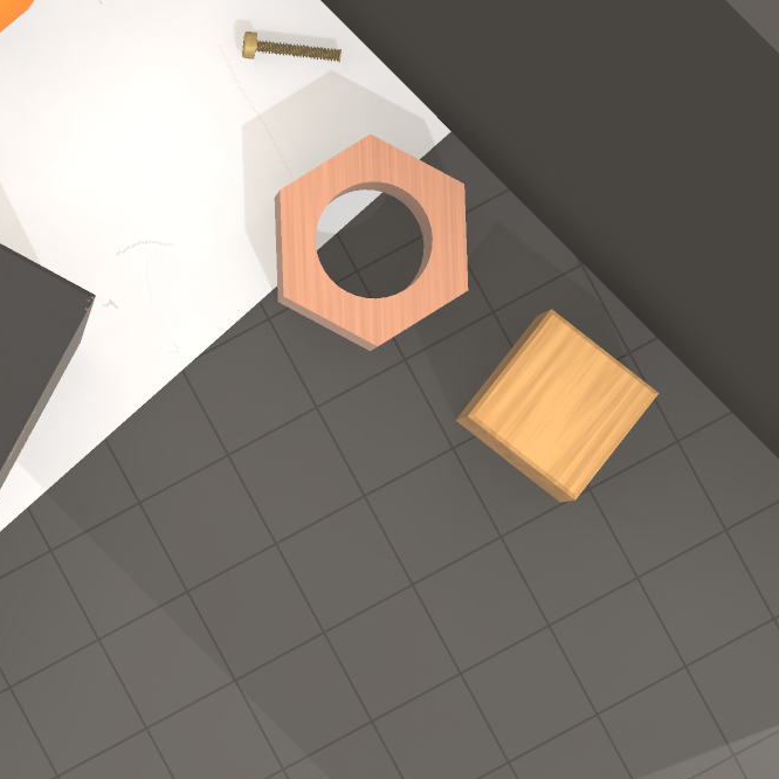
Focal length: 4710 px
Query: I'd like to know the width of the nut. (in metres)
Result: In reality, the nut is 0.045 meters wide.
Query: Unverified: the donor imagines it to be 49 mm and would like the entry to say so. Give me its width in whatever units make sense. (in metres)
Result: Measured across, the nut comes to 0.045 meters.
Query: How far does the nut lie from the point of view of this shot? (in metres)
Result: Measured from the camera, the nut is 0.981 meters away.
